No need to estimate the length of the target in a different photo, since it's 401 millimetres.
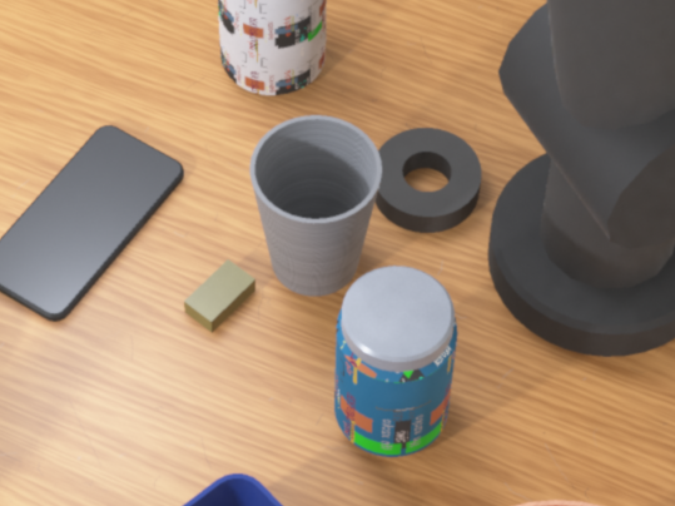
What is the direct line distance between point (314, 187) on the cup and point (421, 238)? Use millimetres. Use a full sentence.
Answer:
Going straight from point (314, 187) on the cup to point (421, 238) covers 80 millimetres.
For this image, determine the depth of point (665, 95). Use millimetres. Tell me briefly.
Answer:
The camera sees point (665, 95) at a depth of 1161 millimetres.
